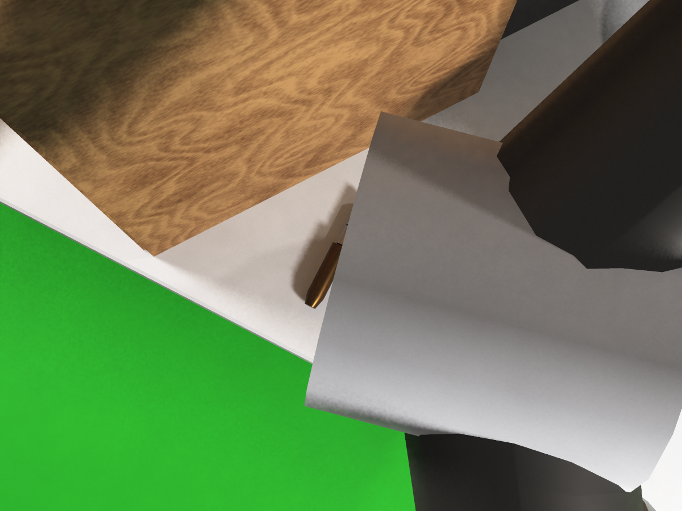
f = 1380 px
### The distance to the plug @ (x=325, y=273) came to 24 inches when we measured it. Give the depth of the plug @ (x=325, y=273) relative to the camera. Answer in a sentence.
The plug @ (x=325, y=273) sits 24 inches from the camera.

